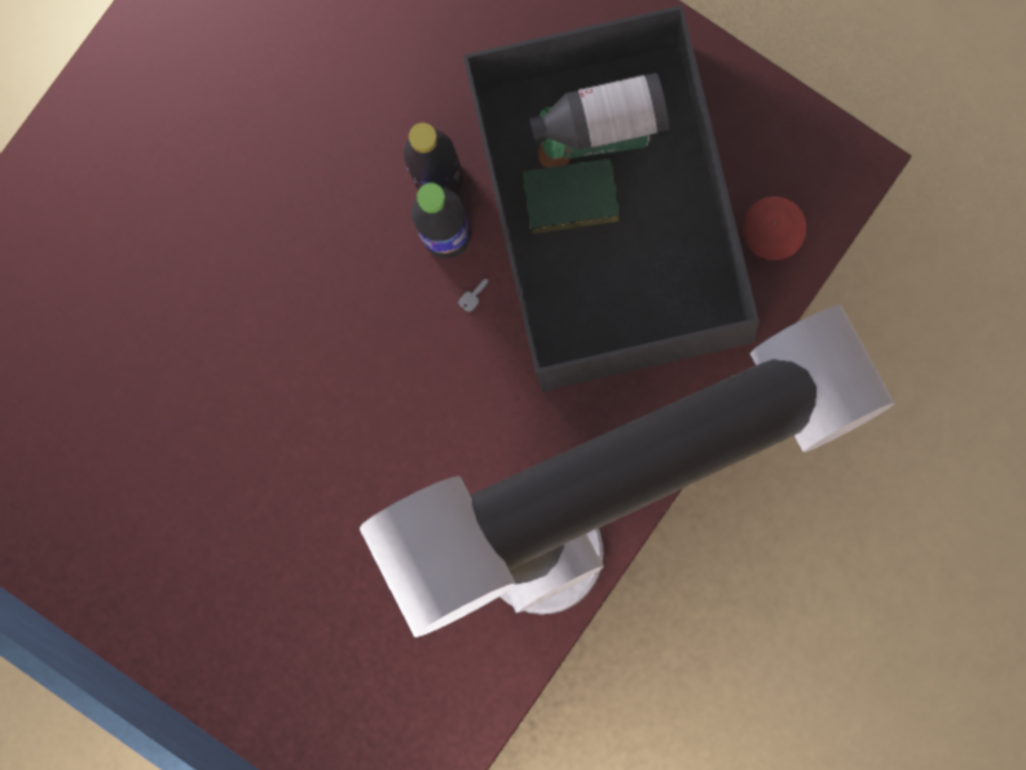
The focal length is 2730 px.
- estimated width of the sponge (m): 0.07
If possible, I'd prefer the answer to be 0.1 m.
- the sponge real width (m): 0.07
